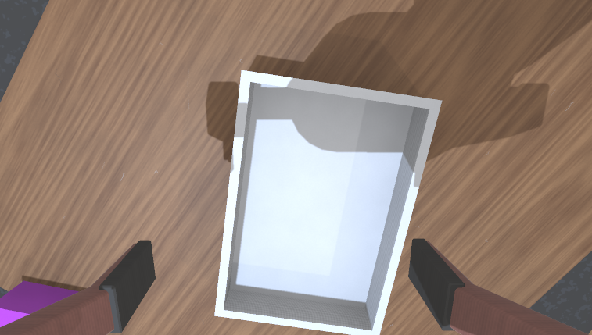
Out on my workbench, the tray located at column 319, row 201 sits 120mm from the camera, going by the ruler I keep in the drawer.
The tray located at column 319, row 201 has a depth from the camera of 120mm.
